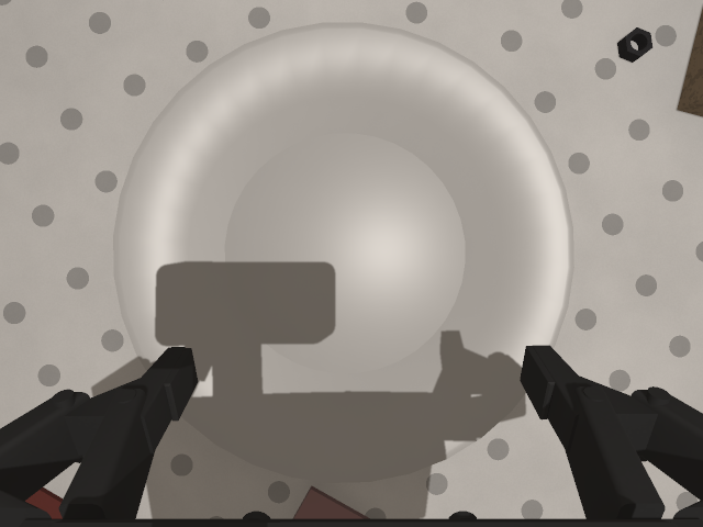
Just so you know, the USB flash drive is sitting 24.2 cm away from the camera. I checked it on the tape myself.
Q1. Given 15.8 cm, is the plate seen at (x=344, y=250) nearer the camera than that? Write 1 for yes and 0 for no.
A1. 0

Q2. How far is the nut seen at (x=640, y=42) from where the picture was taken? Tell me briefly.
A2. Approximately 21.9 cm.

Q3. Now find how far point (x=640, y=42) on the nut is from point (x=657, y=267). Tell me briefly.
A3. Close to 11.4 cm.

